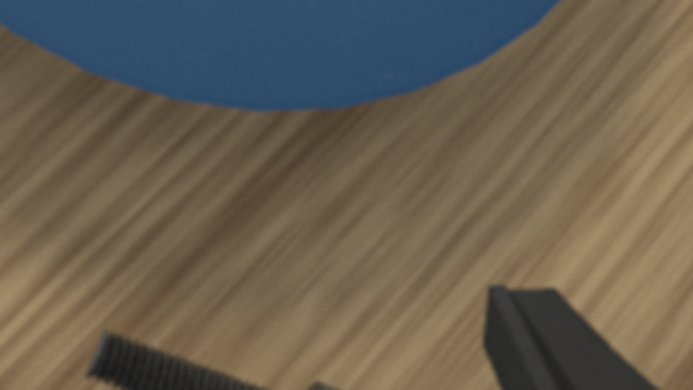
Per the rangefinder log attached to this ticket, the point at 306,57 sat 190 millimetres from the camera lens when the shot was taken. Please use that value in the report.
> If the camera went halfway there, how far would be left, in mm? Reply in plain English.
Going by the figure you gave, it's 95 millimetres.
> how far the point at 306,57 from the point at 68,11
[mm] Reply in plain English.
It comes to 53 millimetres.
